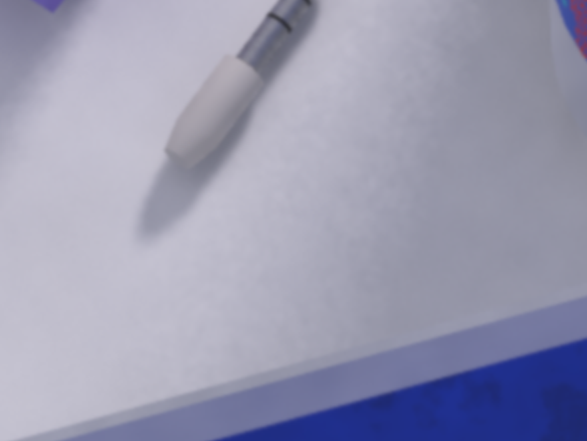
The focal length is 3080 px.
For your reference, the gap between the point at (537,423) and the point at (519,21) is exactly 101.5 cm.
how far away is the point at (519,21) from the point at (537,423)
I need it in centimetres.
101.5
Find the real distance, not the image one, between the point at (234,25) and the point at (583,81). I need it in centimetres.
9.6
